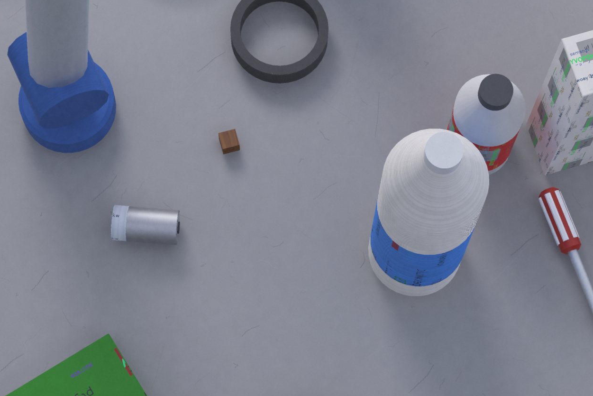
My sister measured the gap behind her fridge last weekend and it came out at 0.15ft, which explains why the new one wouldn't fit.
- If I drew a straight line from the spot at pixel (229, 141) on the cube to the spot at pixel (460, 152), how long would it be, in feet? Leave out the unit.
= 1.2
